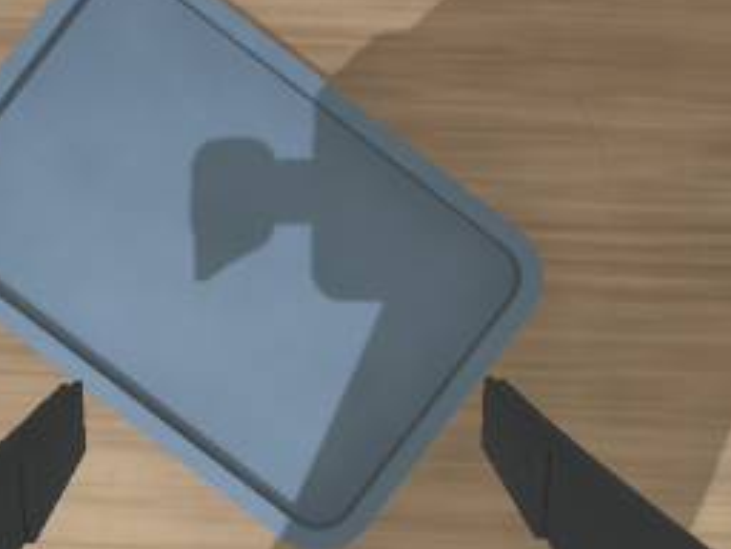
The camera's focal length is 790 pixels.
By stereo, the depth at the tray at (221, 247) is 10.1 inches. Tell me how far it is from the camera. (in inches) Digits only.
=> 10.1
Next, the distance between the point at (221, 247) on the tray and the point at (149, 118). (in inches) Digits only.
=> 1.9
